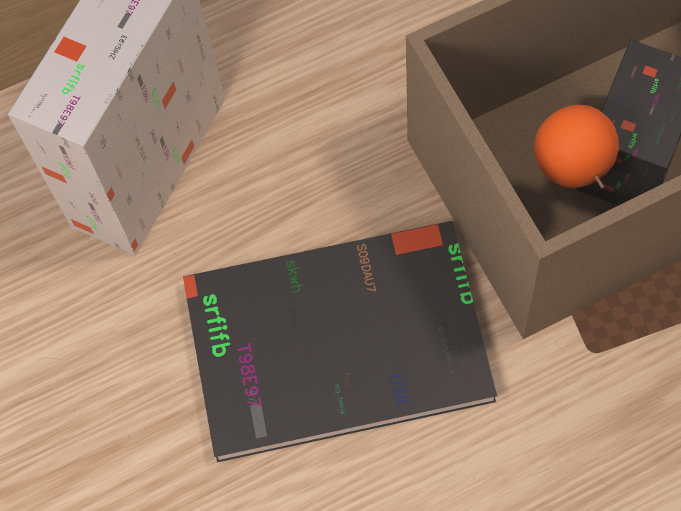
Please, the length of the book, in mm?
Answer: 221mm
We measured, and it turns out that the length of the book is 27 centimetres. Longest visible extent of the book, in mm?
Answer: 270mm
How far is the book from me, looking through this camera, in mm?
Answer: 1380mm
